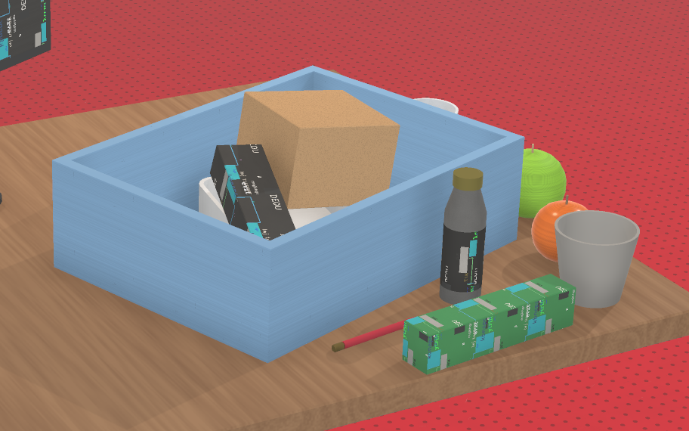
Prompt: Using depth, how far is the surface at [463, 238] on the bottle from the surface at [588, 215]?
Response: 0.15 m

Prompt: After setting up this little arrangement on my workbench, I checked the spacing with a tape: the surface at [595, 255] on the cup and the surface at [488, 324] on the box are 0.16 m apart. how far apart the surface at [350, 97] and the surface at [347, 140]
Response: 0.11 m

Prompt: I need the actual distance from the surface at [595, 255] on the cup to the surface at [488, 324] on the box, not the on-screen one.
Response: 0.16 m

